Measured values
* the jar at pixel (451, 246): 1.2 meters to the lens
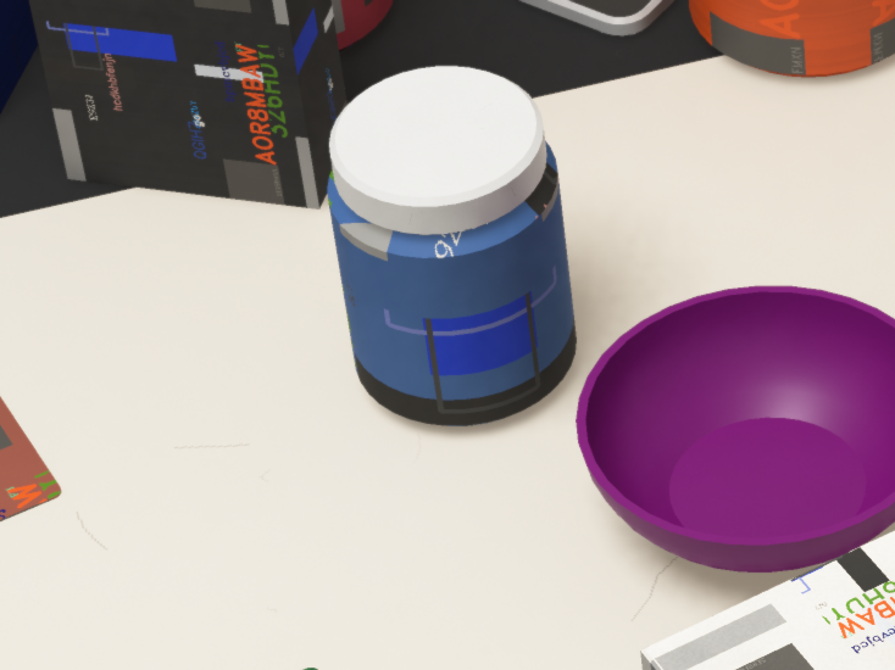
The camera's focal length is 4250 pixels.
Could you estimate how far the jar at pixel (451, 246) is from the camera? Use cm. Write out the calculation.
Depth ~ 120.0 cm (your figure)
No estimate is needed, so the answer is 120.0 cm.
